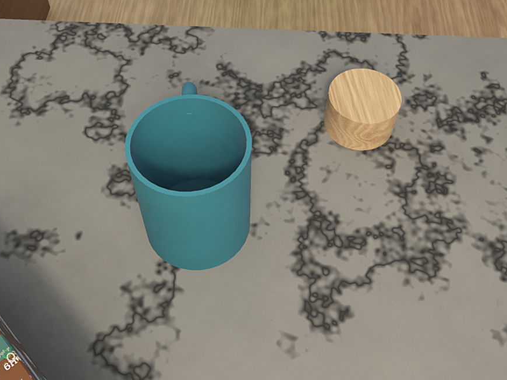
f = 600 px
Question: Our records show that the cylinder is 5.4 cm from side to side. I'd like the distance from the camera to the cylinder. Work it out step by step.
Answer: Real size = 5.4 cm, as given
Edge pixels: (327, 97), (395, 120)
Size in the image = sqrt((395 - 327)^2 + (120 - 97)^2) = 72 px
Distance = focal length * real size / size in the image = 600 * 5.4 / 72 = 45.0 cm
